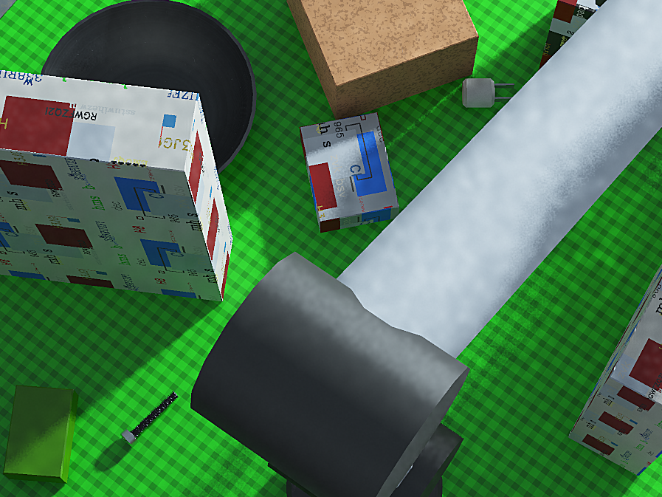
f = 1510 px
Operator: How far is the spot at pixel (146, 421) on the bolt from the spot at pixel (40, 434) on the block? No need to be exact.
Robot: Around 8 centimetres
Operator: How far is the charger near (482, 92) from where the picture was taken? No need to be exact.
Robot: Around 129 centimetres
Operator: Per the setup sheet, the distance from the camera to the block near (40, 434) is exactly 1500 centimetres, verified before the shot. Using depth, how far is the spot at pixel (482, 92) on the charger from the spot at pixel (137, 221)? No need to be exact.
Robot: Around 36 centimetres
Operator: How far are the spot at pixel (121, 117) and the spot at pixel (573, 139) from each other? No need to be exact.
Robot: Around 34 centimetres
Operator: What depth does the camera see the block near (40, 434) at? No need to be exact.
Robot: 1500 centimetres can't be right. It looks like about 120 centimetres.
